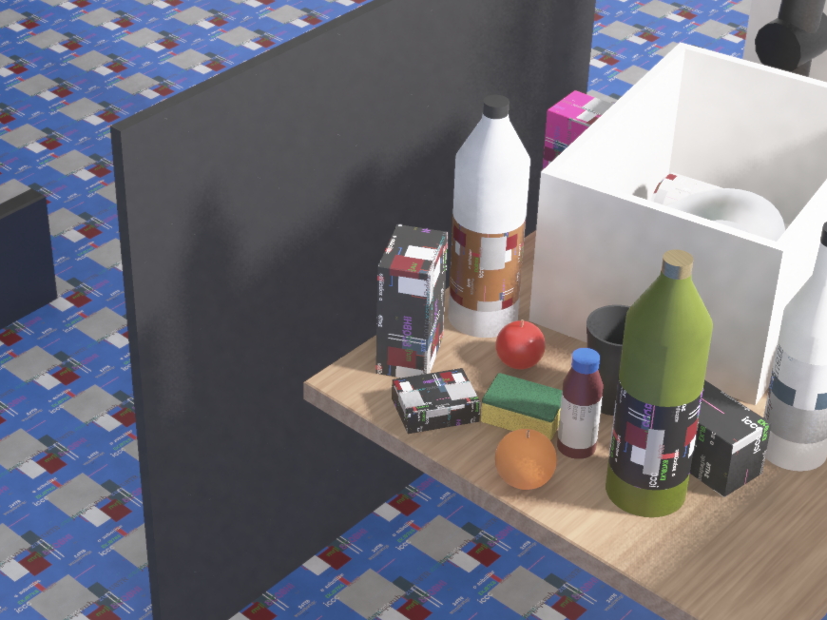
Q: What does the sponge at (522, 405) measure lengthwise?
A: It's about 9 cm long.
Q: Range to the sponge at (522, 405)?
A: Depth: 192 cm.
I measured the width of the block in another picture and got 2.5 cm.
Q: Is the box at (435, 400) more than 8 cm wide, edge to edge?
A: Yes.
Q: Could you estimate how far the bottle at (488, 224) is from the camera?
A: Its depth is about 199 cm.
